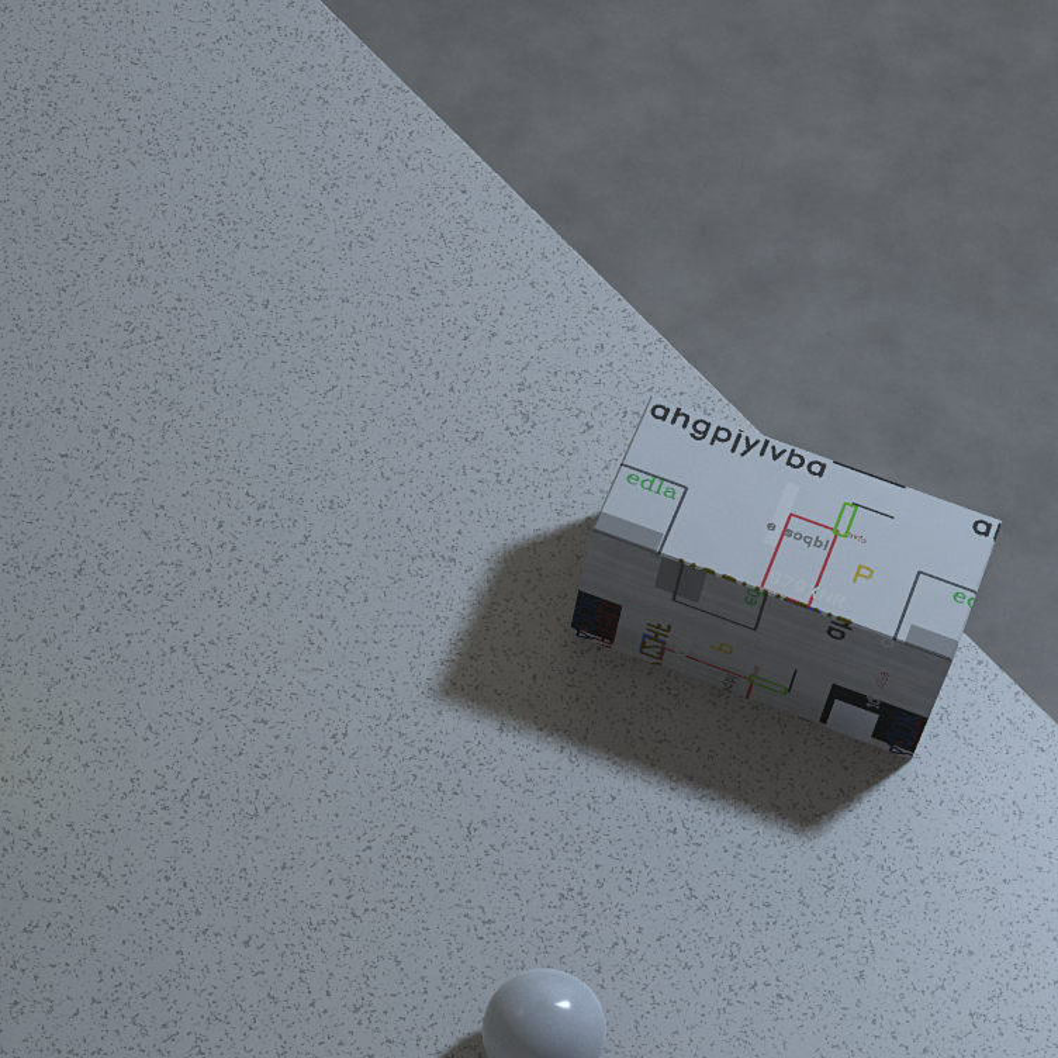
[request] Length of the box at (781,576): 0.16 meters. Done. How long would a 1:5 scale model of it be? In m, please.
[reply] 0.032
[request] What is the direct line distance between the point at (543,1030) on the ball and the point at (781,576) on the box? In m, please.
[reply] 0.224
